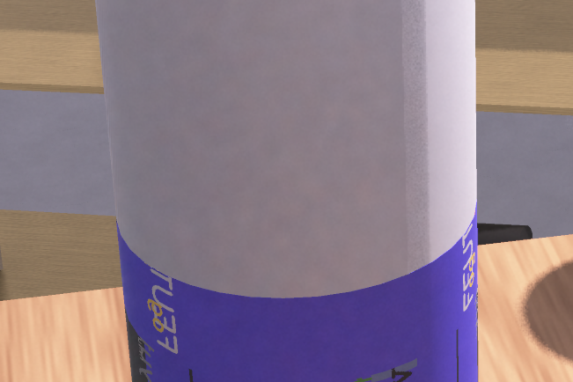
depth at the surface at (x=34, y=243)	203.4 centimeters
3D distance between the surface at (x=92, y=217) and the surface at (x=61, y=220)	2.8 centimeters
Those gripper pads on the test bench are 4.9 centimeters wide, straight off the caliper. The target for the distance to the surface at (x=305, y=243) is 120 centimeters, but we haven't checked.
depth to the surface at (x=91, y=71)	176.5 centimeters
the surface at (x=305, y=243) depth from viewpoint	53.2 centimeters
